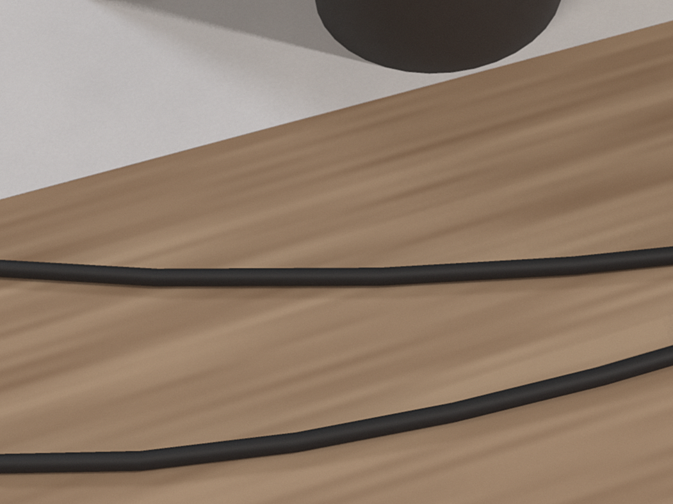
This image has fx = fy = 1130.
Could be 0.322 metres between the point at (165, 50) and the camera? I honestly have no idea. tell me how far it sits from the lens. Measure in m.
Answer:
0.27 metres
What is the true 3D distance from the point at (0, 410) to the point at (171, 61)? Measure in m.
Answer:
0.095 metres
